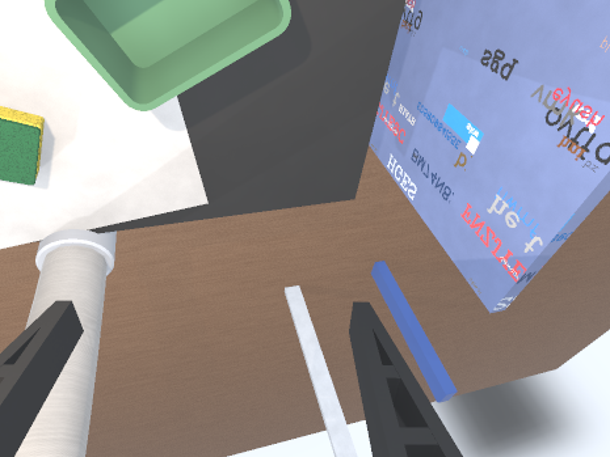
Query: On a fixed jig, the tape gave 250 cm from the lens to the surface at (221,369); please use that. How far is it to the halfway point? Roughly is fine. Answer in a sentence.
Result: Going by the figure you gave, it's 125 cm.
